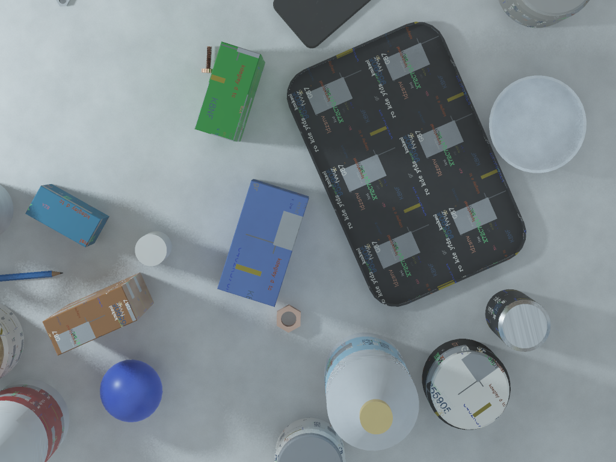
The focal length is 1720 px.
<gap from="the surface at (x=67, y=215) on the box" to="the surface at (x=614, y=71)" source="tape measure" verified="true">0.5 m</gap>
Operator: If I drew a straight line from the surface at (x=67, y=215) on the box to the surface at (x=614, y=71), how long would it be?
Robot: 0.5 m
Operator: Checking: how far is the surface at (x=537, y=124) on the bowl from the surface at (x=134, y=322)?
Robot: approx. 0.4 m
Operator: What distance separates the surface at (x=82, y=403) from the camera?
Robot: approx. 1.55 m
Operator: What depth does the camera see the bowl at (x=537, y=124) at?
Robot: approx. 1.53 m
